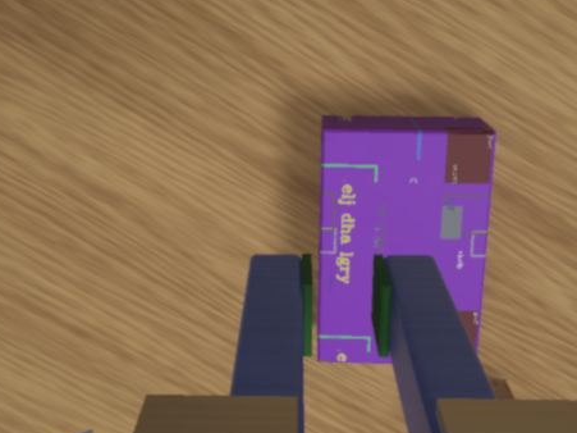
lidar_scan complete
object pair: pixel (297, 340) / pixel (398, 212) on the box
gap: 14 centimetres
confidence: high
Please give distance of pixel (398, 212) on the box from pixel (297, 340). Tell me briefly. That's given as 14 centimetres.
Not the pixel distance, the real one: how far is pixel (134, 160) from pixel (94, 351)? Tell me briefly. 8.3 centimetres
